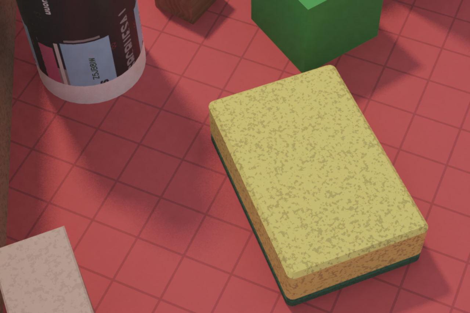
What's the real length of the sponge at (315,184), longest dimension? Around 107 mm, longest side.
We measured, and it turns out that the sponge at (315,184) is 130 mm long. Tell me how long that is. 130 mm.
